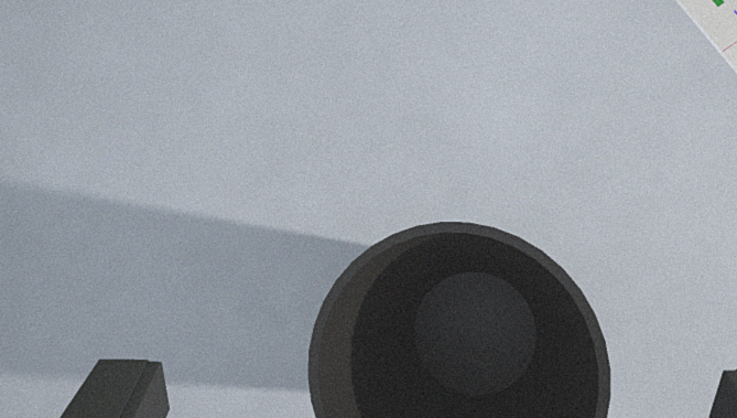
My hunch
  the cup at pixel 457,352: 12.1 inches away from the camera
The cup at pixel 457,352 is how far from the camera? 10.8 inches
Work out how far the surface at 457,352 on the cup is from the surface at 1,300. 9.2 inches
